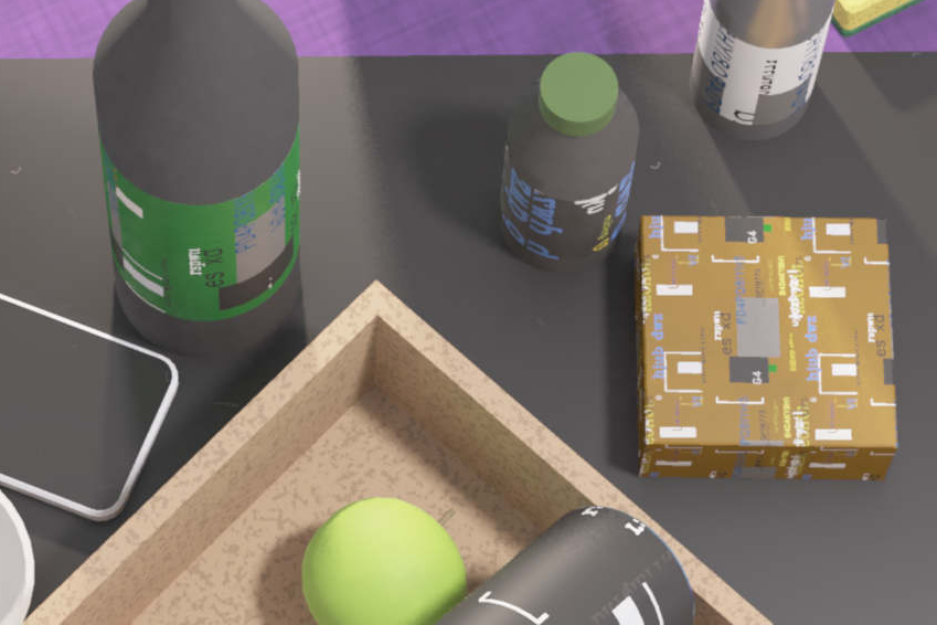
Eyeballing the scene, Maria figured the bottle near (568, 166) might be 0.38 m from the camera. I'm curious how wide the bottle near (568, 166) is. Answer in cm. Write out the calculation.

Depth ≈ 158.3 cm
Edges: (505, 153), (631, 172)
Apparent size = √((631 - 505)² + (172 - 153)²) = 127 px
Focal length ≈ 4040 px
Real size = depth × apparent size / focal length = 158.3 × 127 / 4040 = 5.0 cm
